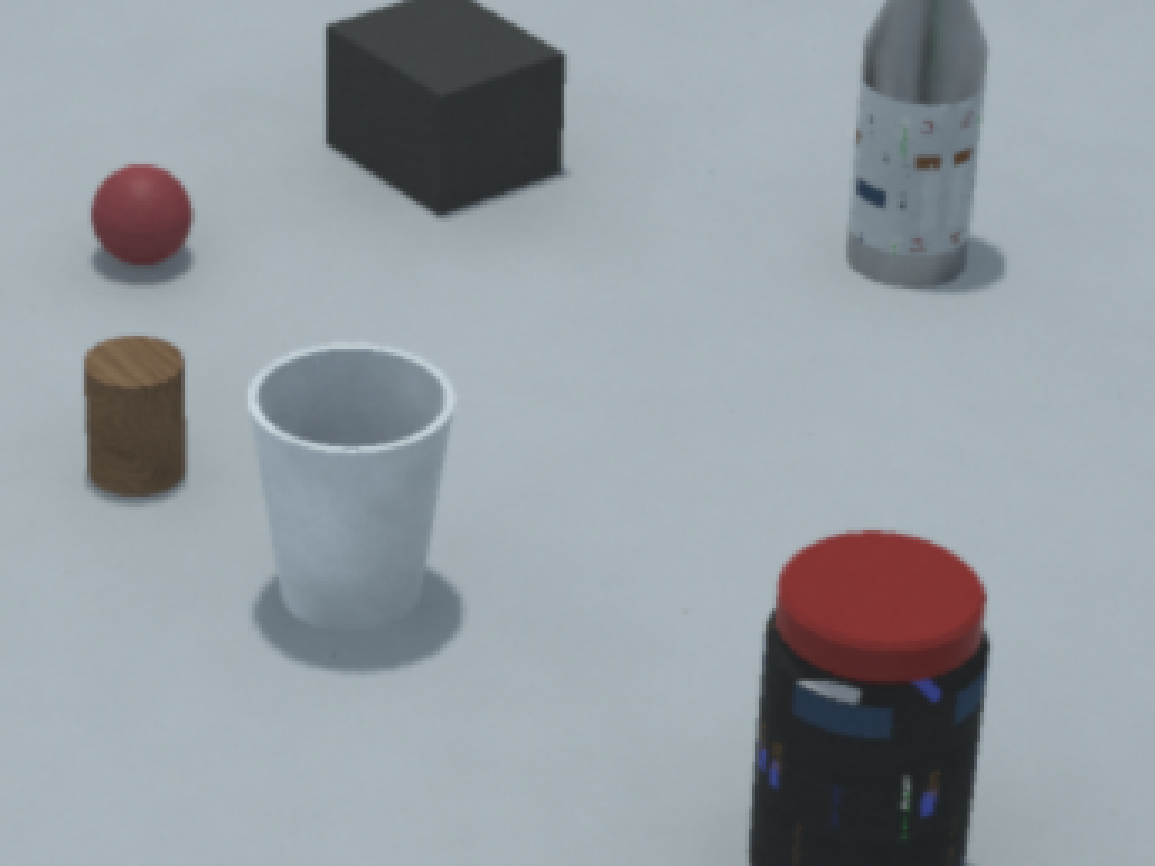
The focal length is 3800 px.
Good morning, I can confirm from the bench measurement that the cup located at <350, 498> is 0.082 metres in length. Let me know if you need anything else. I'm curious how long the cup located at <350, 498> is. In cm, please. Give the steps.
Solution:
True size = 8.2 cm (given)
Answer: 8.2 cm
